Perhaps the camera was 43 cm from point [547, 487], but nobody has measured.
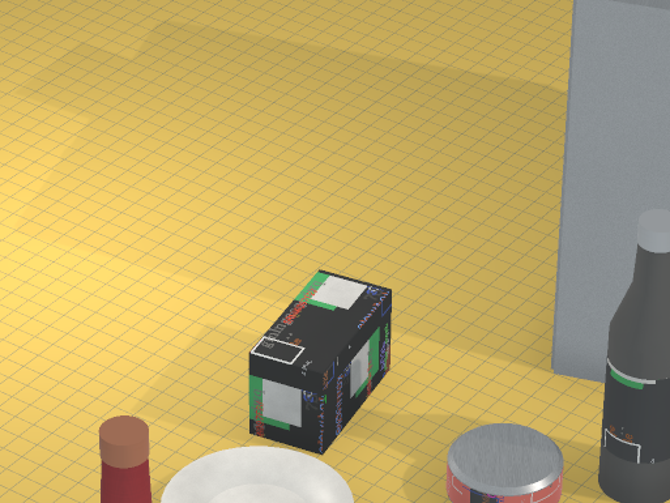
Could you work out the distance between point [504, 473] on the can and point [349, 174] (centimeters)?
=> 47
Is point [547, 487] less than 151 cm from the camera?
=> no
